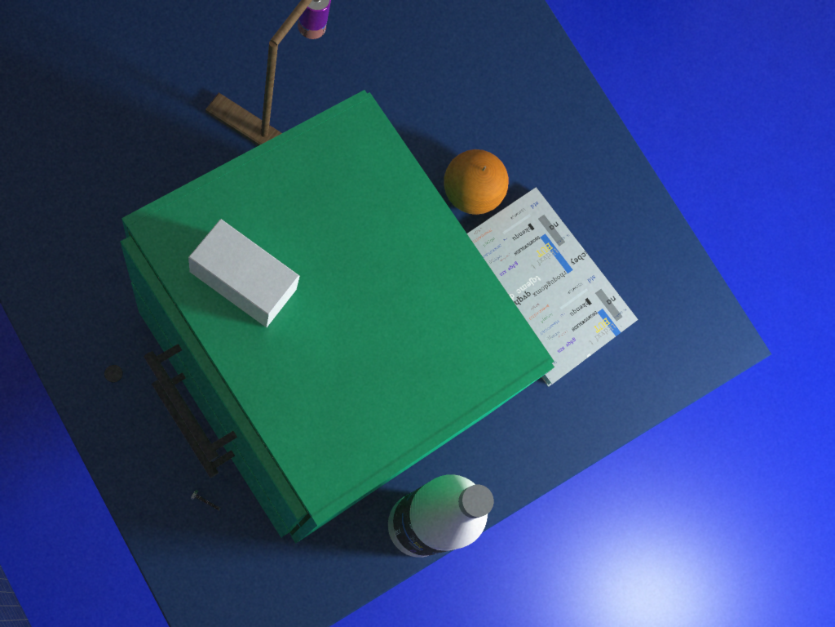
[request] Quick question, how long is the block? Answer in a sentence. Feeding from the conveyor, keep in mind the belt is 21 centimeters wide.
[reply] Along its longest axis, the block measures 10 centimeters.
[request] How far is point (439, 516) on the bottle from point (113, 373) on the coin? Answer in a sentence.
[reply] From point (439, 516) on the bottle to point (113, 373) on the coin it is 45 centimeters.
